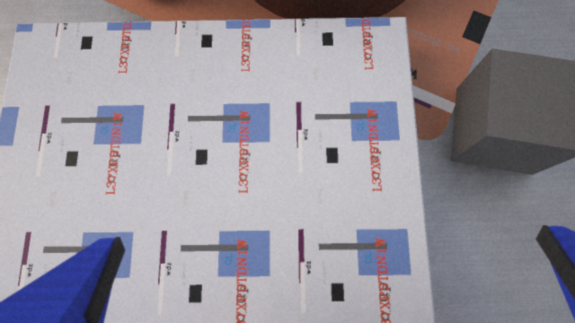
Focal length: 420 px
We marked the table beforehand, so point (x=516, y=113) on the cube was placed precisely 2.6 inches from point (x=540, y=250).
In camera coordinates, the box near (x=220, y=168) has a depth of 6.5 inches.
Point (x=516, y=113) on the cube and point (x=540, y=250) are 2.6 inches apart.
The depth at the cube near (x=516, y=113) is 6.2 inches.
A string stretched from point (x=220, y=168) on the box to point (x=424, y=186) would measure 3.6 inches.
